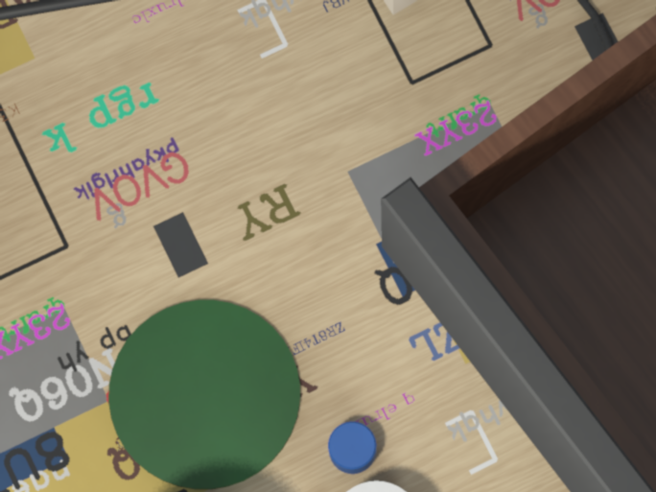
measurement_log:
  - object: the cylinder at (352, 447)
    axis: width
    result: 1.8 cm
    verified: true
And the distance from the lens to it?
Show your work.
True span = 1.8 cm, as given
Edges: (328, 447), (375, 447)
Span in pixels = 375 − 328 = 47 px
Focal length ≈ 2380 px
Depth = focal length × true span / span in pixels = 2380 × 1.8 / 47 = 91.1 cm
